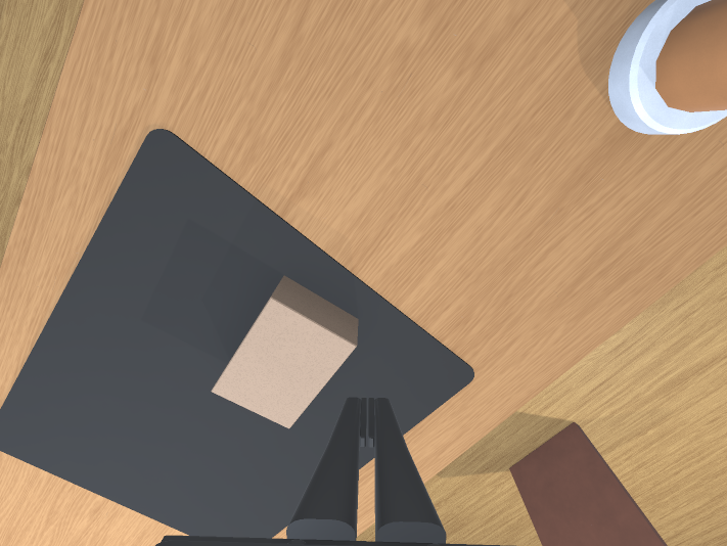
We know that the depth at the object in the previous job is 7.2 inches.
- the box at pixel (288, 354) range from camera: 10.5 inches
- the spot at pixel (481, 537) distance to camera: 67.6 inches
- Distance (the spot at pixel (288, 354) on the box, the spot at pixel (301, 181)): 5.6 inches
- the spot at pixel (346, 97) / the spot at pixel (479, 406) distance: 12.9 inches
